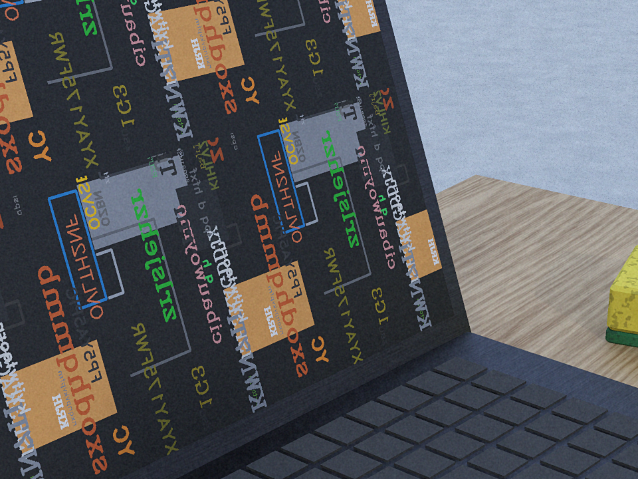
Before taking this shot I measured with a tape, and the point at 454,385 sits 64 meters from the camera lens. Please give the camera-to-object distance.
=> I think there's been a mix-up: it looks like 0.629 meters, not 64 meters.
